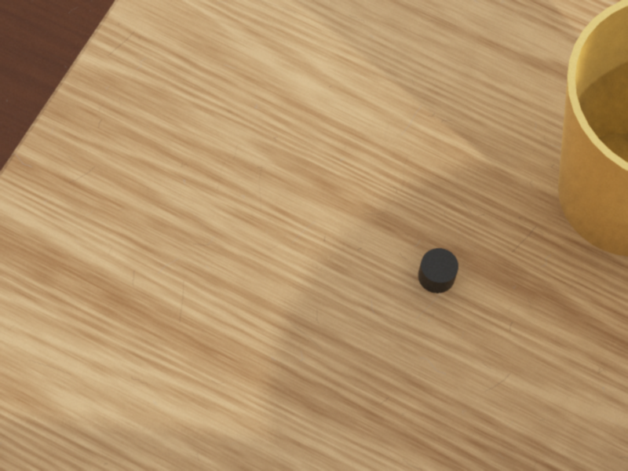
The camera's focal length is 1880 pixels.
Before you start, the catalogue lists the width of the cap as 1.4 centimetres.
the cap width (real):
1.4 centimetres.
